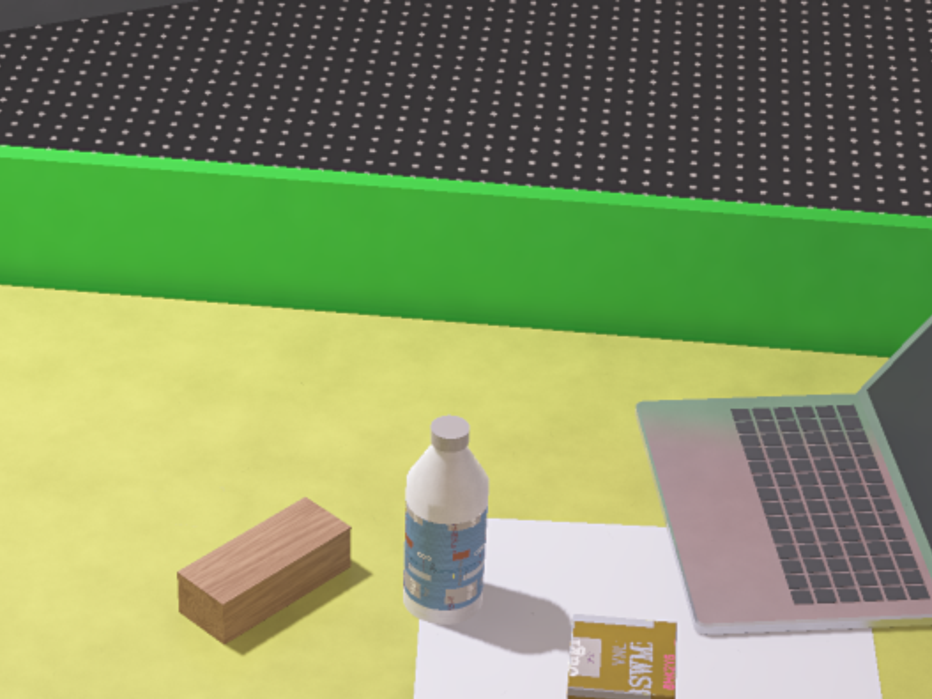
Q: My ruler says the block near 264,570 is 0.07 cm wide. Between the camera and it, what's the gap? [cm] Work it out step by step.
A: 0.07 cm can't be right, so I'll go by the picture.
True span ≈ 6.8 cm
Edges: (243, 533), (287, 605)
Span in the image = √((287 − 243)² + (605 − 533)²) = 84 px
Focal length ≈ 2440 px
Distance from the camera = focal length × true span ÷ span in the image = 2440 × 6.8 ÷ 84 = 197.5 cm
